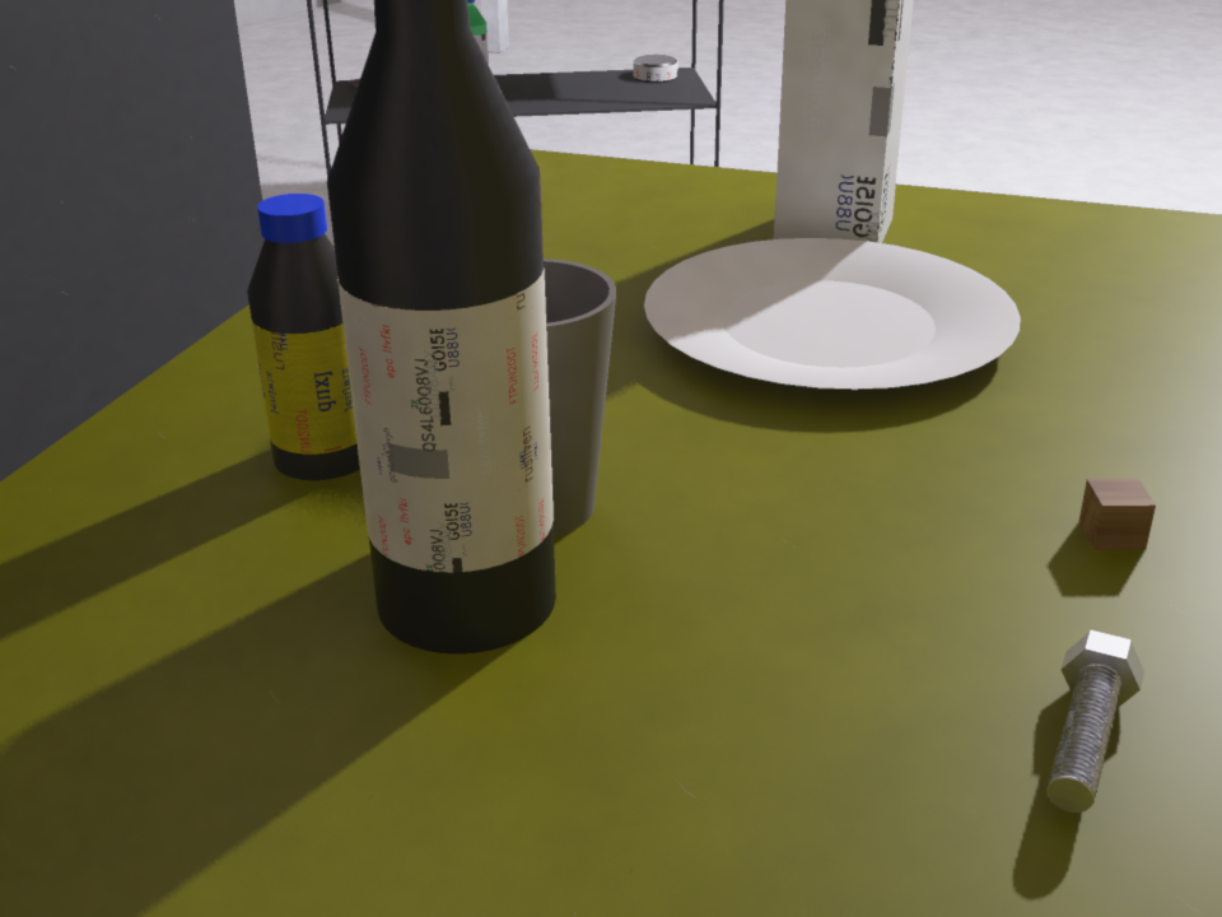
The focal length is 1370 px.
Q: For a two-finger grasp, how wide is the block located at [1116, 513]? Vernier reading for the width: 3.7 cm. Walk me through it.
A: Real size ≈ 3.7 cm, as given
No estimate is needed, so the answer is 3.7 cm.
